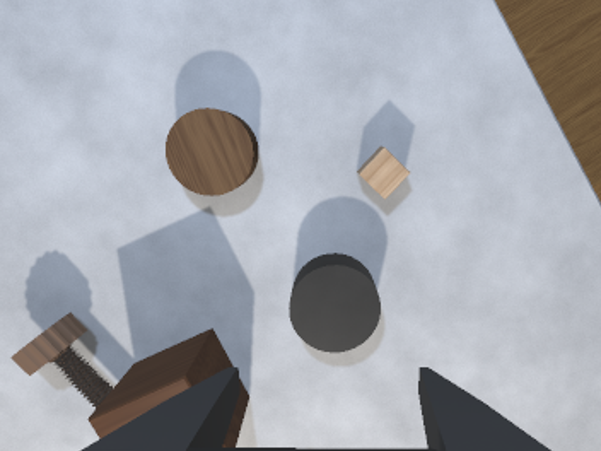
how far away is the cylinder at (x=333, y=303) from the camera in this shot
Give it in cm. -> 28.7 cm
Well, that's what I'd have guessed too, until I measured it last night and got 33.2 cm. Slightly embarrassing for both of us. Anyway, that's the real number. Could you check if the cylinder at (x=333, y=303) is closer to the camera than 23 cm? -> no
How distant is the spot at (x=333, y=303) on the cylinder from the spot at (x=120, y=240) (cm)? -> 16 cm
